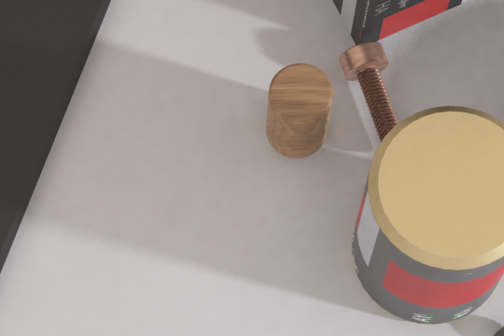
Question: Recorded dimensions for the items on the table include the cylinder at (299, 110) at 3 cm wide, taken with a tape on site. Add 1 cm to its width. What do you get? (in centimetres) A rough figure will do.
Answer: 4 cm.

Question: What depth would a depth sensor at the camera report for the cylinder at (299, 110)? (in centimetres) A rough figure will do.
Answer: About 90 cm.

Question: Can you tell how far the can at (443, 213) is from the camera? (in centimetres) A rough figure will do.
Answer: About 83 cm.

